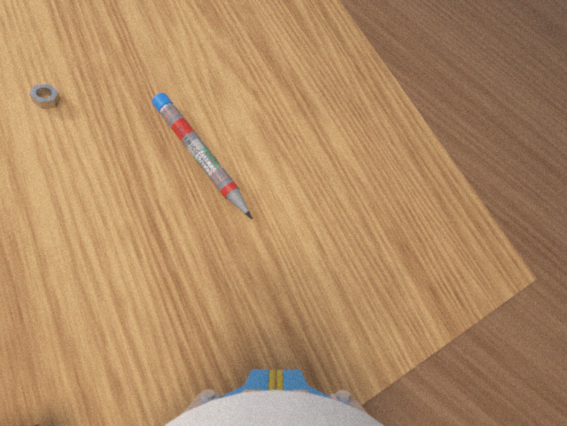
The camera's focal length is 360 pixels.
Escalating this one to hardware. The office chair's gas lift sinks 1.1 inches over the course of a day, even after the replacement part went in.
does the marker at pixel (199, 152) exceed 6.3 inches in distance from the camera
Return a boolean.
true
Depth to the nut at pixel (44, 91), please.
8.4 inches
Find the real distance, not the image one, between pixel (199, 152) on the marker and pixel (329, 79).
5.9 inches
